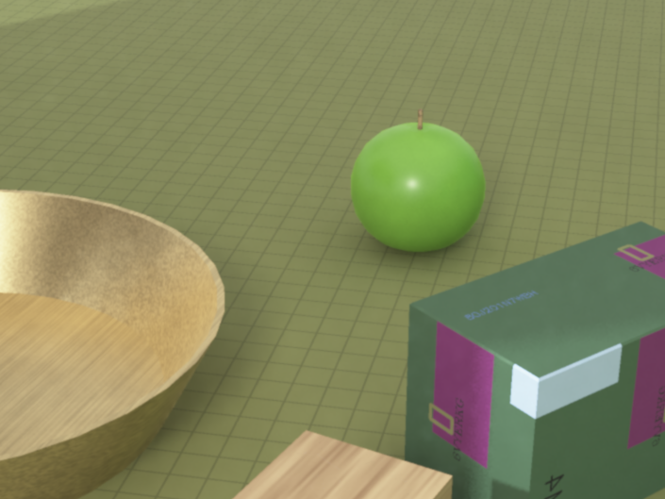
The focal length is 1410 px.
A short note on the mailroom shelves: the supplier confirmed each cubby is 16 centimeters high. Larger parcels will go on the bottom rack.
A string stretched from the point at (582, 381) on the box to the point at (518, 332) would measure 3 centimeters.
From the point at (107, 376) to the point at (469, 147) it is 22 centimeters.
